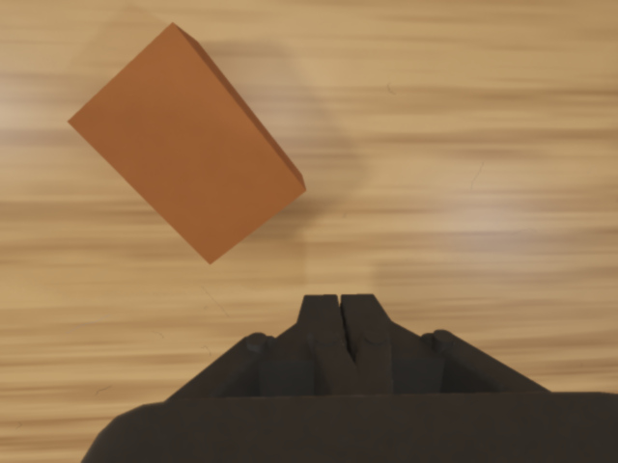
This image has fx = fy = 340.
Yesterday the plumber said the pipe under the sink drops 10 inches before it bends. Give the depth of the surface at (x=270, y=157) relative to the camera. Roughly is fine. The range from the camera to the surface at (x=270, y=157) is 3 inches.
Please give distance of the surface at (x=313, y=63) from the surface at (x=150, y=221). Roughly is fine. The straight-line distance between the surface at (x=313, y=63) and the surface at (x=150, y=221) is 3 inches.
